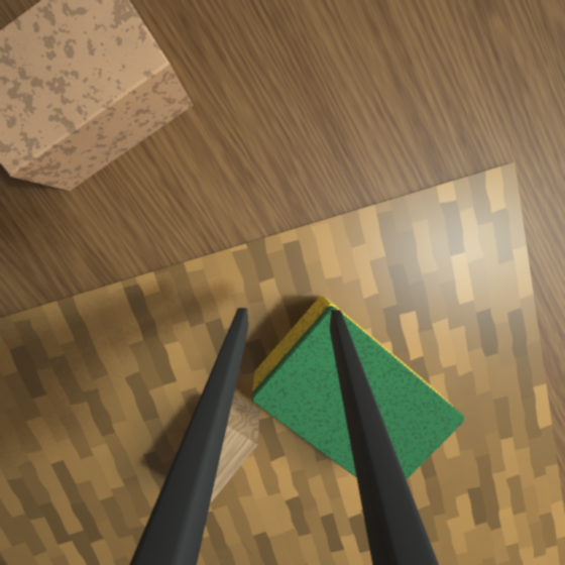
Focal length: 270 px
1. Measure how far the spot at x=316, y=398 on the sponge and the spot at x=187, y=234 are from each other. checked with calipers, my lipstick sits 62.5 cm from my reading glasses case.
About 11.7 cm.
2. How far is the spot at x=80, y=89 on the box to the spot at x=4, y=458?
About 22.3 cm apart.
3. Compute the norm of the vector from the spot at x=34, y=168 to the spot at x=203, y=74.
About 9.5 cm.
